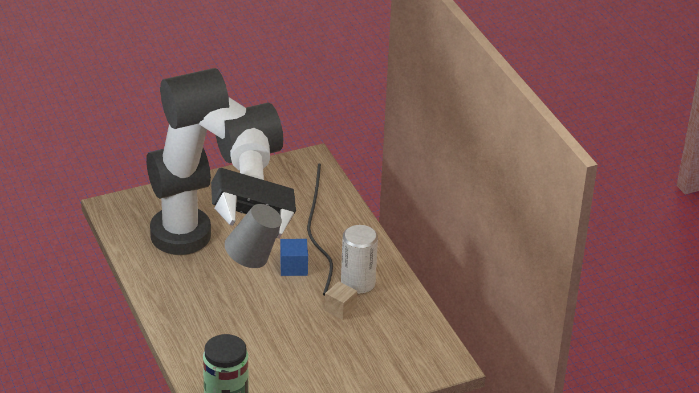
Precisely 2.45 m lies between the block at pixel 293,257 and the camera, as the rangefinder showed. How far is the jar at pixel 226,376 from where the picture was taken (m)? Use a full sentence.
Measured from the camera, the jar at pixel 226,376 is 2.19 m away.

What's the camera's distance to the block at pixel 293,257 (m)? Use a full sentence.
The distance from the camera to the block at pixel 293,257 is 2.45 m.

